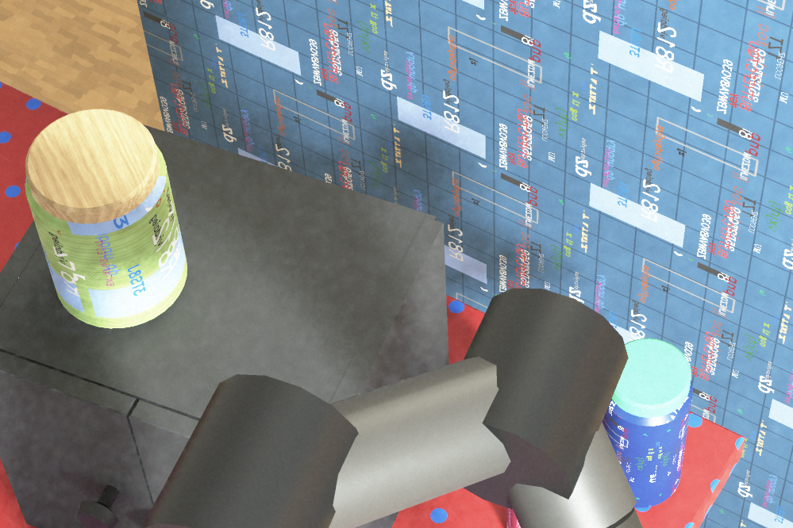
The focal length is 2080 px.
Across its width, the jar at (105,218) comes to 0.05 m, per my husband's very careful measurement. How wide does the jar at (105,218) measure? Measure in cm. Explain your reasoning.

Physical size = 5.0 cm (given)
Answer: 5.0 cm
